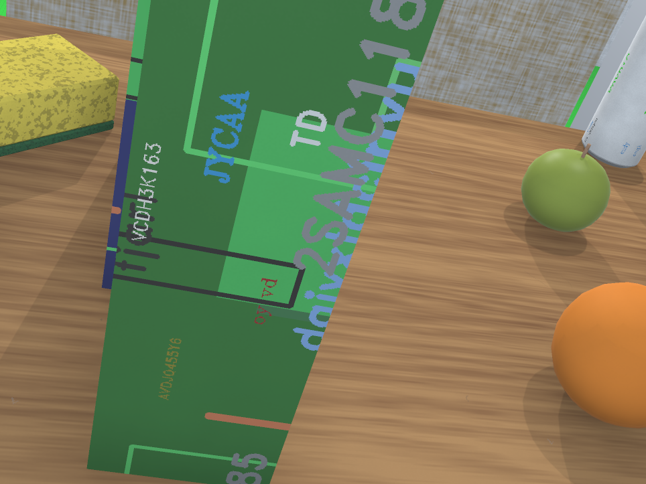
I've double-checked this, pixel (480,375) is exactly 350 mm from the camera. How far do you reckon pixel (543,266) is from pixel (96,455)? ~283 mm
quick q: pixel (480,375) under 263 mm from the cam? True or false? False
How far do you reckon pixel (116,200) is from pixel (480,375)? ~179 mm
